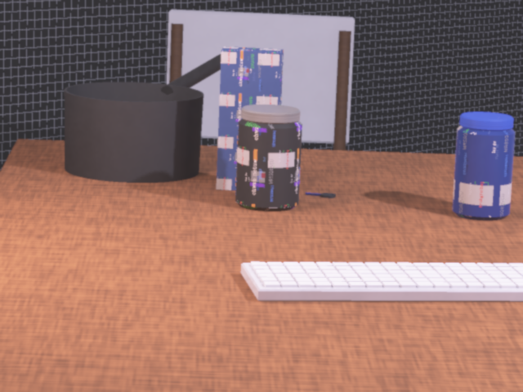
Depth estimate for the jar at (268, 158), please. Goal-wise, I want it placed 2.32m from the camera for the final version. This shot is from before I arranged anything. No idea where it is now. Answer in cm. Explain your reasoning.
Actual size: about 14.3 cm
Opposite edges: (266, 211), (270, 105)
Size in the image = sqrt((270 - 266)^2 + (211 - 105)^2) = 106 px
Focal length: about 2090 px
Depth = focal length * actual size / size in the image = 2090 * 14.3 / 106 = 282.0 cm
